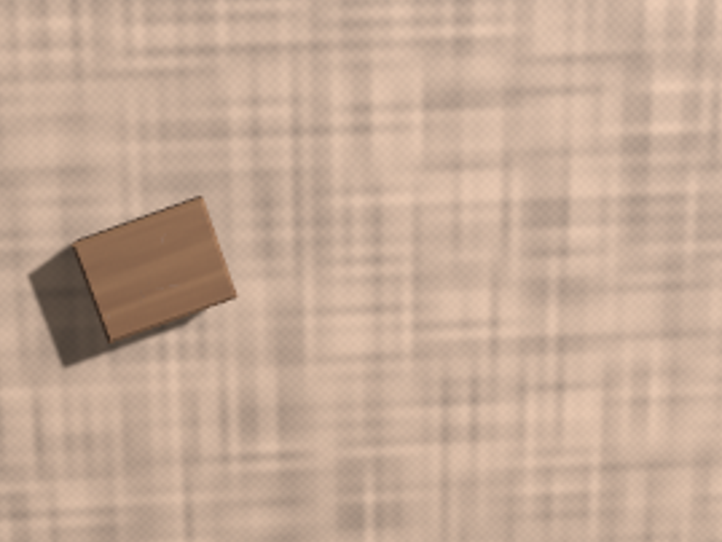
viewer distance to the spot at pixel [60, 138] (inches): 8.1
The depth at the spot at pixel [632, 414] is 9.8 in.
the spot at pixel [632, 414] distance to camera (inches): 9.8
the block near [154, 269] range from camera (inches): 7.9
